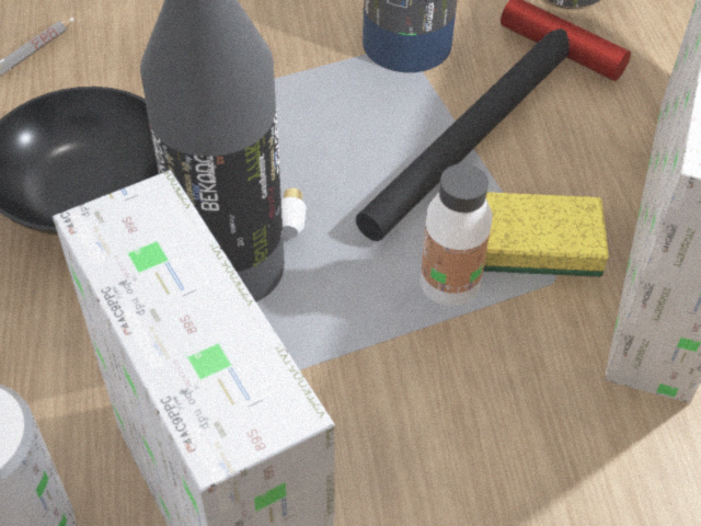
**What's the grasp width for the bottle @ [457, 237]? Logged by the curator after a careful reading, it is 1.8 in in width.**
1.8 in

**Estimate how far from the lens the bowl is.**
approximately 36.8 in

